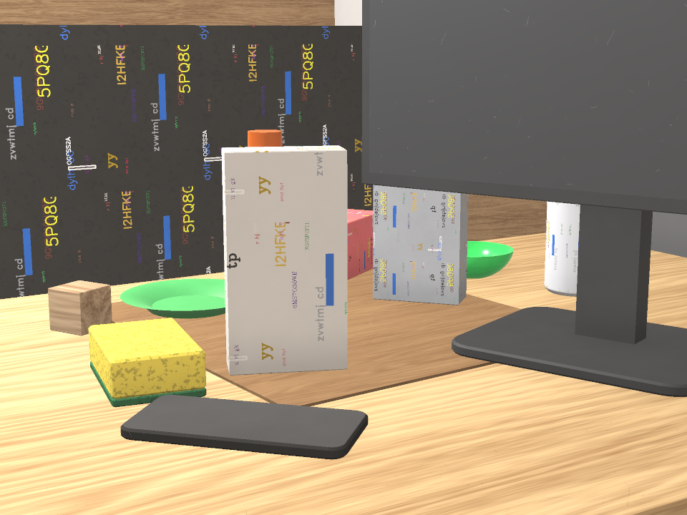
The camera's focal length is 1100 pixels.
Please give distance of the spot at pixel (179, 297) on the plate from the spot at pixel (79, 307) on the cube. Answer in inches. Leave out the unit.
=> 5.7
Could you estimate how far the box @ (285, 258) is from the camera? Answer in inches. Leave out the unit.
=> 34.3
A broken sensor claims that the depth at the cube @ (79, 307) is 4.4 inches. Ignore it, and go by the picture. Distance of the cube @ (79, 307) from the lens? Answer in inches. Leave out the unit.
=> 39.6
